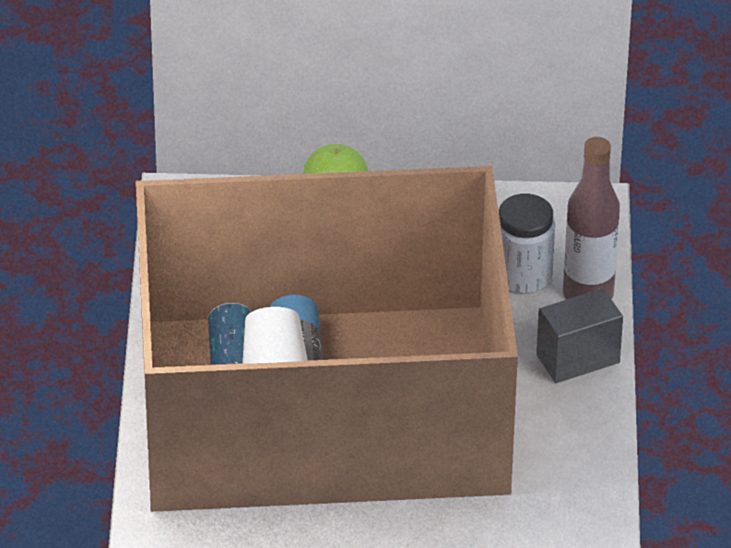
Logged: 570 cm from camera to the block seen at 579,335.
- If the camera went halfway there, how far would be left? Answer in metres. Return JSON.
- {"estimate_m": 2.85}
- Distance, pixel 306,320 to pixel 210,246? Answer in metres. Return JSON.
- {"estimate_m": 0.16}
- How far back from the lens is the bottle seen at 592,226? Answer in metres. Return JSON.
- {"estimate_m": 5.74}
